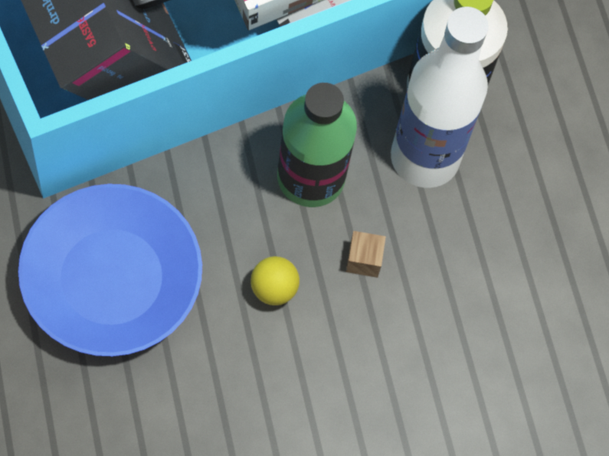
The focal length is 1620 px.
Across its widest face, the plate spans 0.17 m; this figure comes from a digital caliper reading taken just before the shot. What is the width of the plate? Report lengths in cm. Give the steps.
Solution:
Physical size = 17.0 cm (given)
So the width is 17.0 cm.
